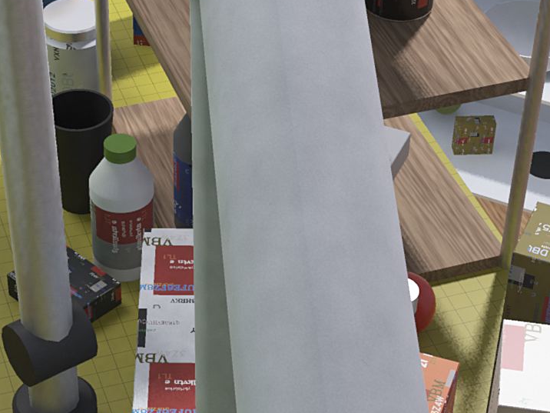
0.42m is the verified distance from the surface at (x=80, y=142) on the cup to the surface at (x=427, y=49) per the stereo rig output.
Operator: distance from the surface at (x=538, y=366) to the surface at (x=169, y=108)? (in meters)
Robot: I get 0.77m.
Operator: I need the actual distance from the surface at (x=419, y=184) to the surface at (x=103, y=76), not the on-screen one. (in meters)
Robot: Straight line: 0.42m.
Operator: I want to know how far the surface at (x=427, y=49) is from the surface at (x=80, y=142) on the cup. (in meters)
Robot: I get 0.42m.
